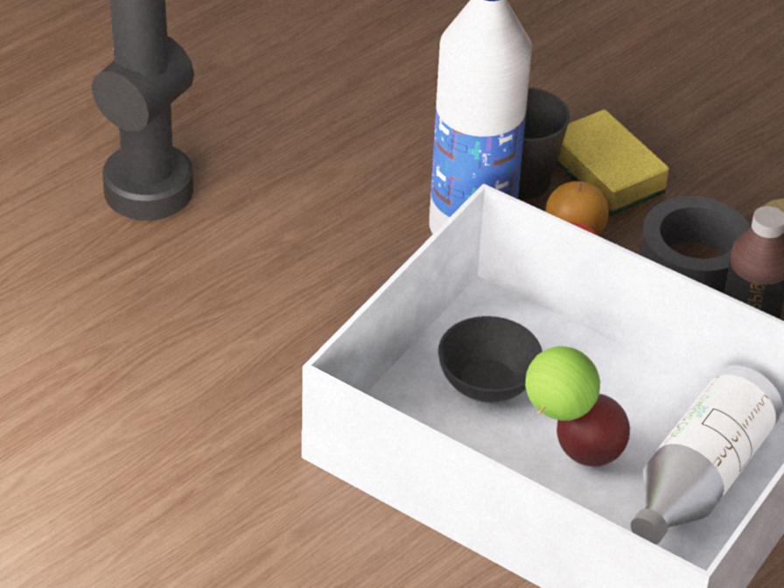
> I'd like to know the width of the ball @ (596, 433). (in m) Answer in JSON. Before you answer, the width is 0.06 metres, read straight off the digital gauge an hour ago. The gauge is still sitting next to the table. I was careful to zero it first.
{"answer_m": 0.06}
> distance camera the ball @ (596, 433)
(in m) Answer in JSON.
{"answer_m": 1.81}
